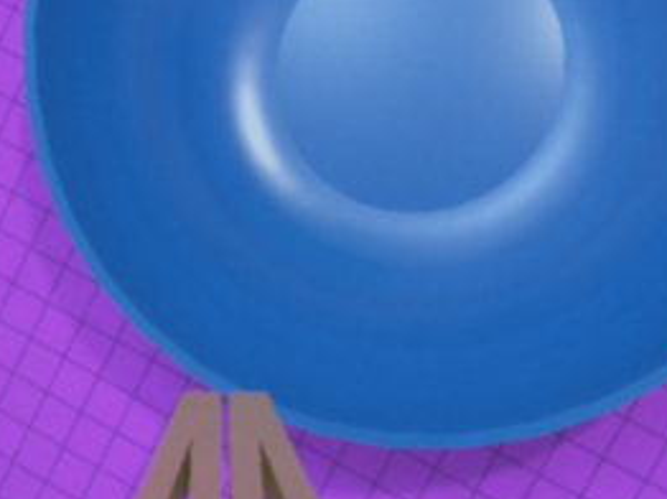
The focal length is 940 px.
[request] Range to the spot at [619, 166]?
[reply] 23.1 cm
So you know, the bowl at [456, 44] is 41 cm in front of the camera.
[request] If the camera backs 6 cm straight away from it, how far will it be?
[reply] 47 cm
